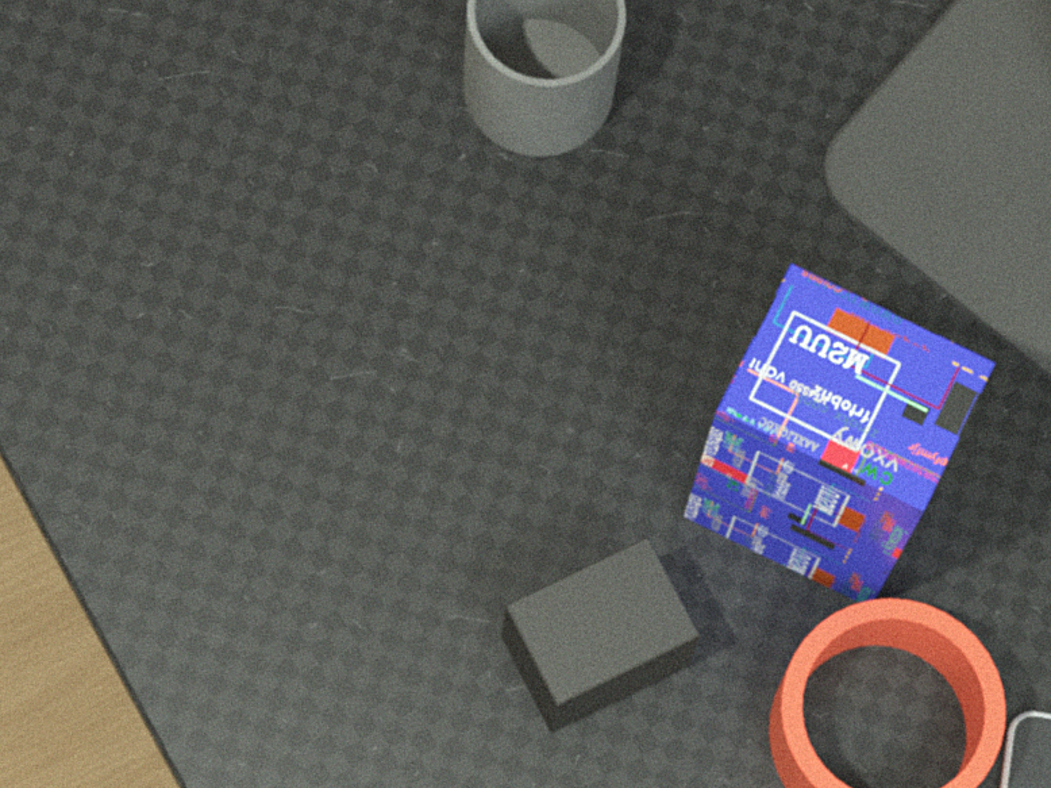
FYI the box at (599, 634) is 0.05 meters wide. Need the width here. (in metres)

0.05

